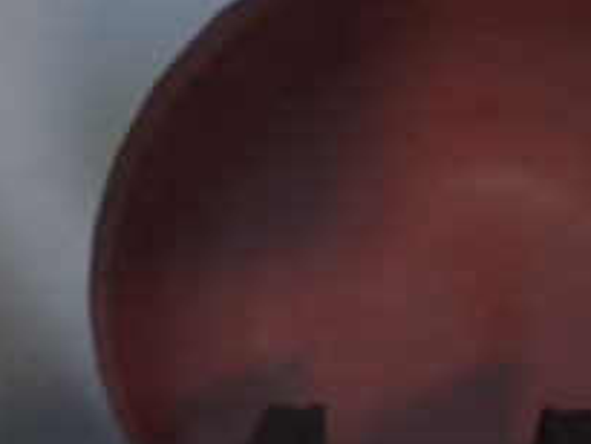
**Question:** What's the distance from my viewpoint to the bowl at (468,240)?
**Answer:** 7.9 cm.

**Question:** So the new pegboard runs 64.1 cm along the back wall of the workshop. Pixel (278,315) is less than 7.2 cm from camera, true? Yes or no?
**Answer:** No.

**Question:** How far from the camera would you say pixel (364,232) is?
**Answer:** 8.1 cm.

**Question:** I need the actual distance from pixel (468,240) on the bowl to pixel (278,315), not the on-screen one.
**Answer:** 3.3 cm.

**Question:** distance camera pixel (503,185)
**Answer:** 7.6 cm.

